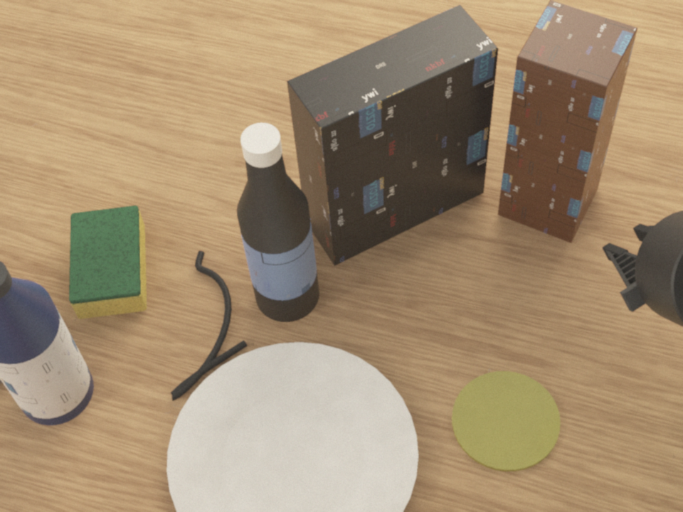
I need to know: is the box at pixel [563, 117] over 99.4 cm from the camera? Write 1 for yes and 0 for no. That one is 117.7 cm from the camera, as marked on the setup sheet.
1

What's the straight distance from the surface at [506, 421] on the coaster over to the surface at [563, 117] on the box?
roughly 33.7 cm

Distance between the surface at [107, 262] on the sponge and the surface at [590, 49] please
roughly 60.4 cm

